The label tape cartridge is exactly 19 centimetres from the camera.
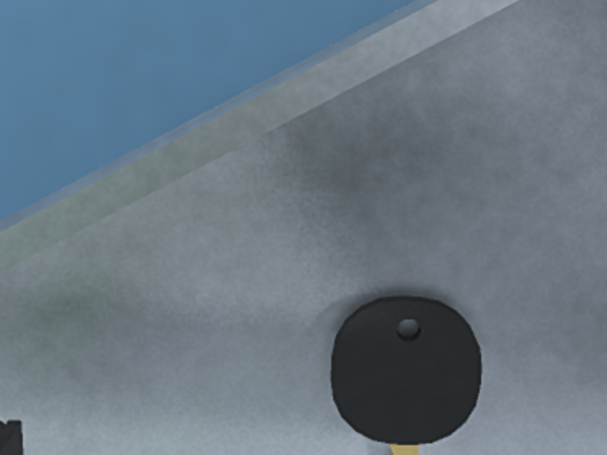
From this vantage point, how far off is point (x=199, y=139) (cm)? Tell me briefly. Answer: Maybe 12.3 centimetres.
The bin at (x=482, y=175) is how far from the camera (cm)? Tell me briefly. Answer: I'd estimate 18.9 centimetres.
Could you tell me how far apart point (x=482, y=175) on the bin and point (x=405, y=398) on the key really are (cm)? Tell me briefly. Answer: Somewhere around 4 centimetres.
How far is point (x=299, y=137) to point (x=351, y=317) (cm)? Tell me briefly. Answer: Somewhere around 3.2 centimetres.
